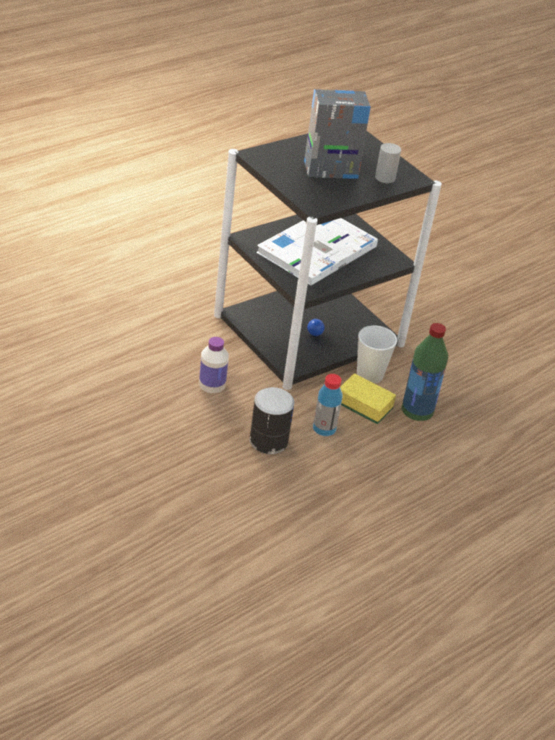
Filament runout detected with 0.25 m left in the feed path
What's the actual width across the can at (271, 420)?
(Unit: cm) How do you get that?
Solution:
Depth ≈ 214.3 cm
Edges: (252, 418), (290, 423)
Span in the image = √((290 − 252)² + (423 − 418)²) = 38 px
Focal length ≈ 1160 px
True span = depth × span in the image ÷ focal length = 214.3 × 38 ÷ 1160 = 7.0 cm
